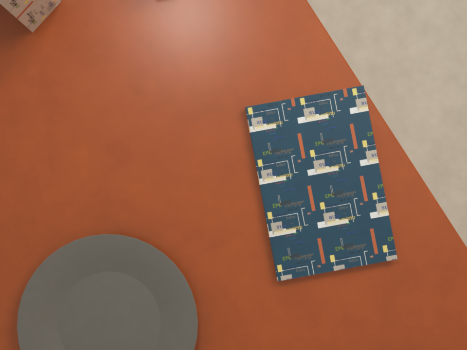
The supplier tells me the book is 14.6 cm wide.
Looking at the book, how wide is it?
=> 14.6 cm
